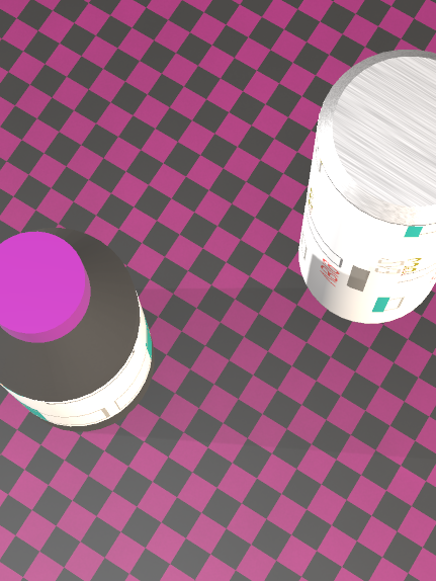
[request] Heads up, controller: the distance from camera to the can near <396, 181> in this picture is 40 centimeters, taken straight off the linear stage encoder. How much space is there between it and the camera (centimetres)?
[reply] 40 centimeters.
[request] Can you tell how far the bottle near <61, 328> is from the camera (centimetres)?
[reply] 41.6 centimeters.
